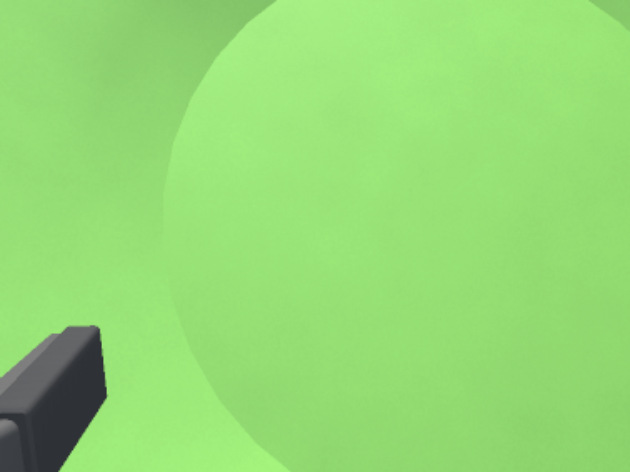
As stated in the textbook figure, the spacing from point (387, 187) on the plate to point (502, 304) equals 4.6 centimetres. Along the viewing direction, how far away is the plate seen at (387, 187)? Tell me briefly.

That's 17.7 centimetres.

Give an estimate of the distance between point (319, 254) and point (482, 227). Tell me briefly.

It comes to 4.8 centimetres.

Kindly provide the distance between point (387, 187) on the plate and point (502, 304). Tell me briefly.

Straight line: 4.6 centimetres.

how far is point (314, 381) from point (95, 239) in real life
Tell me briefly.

I get 6.9 centimetres.

